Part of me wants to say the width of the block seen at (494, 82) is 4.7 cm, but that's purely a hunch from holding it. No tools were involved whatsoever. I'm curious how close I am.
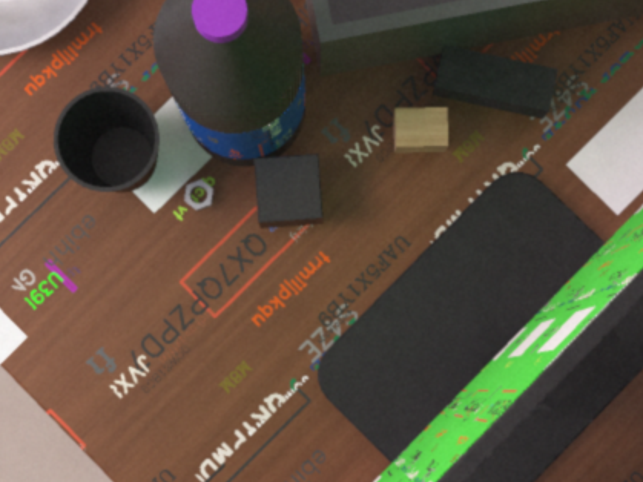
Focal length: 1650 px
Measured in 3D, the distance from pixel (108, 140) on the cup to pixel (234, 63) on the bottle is 28.8 cm.
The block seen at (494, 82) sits 117.5 cm from the camera.
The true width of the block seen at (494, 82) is 3.5 cm.
